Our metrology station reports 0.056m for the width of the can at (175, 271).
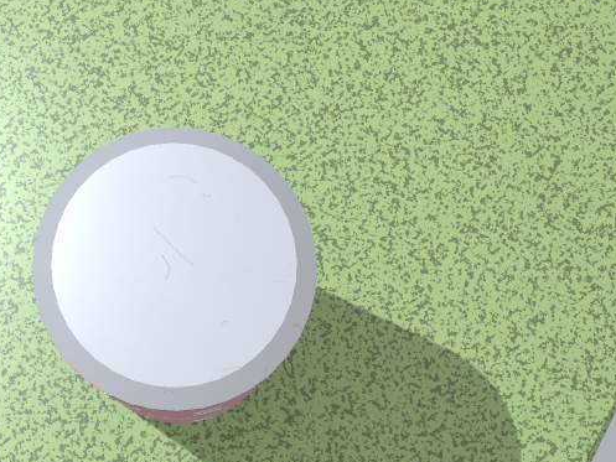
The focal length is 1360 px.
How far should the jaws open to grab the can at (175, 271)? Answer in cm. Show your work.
Real size ≈ 5.6 cm (given)
No estimate is needed, so the answer is 5.6 cm.
